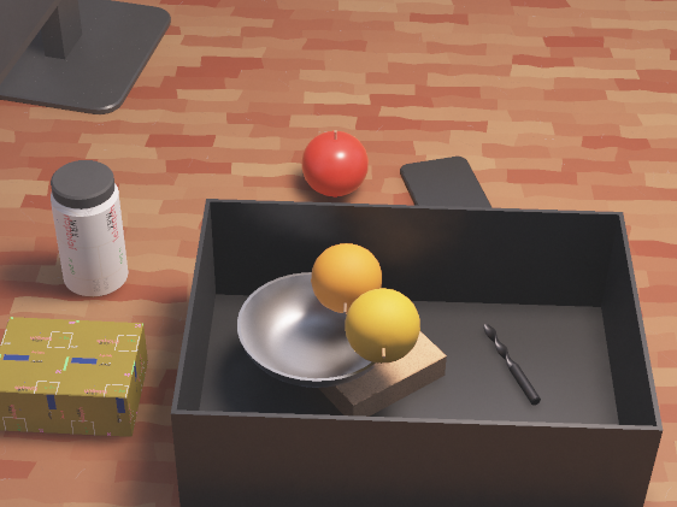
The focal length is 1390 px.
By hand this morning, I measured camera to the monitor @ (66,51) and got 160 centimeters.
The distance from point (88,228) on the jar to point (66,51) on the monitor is 41.2 centimeters.
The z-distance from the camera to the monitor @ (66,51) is 160 centimeters.
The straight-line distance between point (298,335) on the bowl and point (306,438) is 18.1 centimeters.
